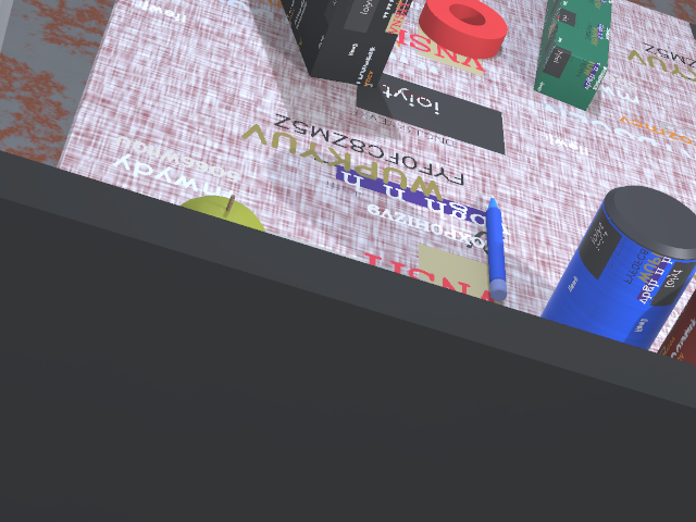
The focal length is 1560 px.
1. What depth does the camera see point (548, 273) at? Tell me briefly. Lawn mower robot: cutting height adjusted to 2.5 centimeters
About 103.7 centimeters from the camera.
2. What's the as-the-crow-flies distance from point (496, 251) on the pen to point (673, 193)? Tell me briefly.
Close to 23.3 centimeters.
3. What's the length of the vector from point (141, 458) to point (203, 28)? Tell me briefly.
Just about 73.5 centimeters.
